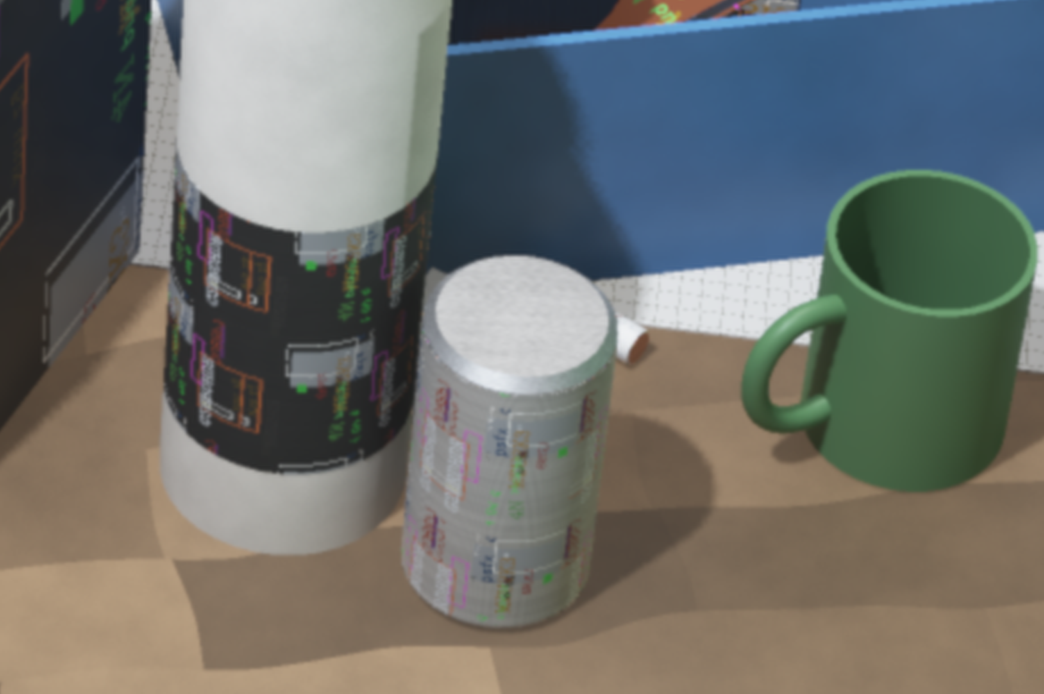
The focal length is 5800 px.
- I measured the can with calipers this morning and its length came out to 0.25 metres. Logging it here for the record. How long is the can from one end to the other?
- 0.25 metres
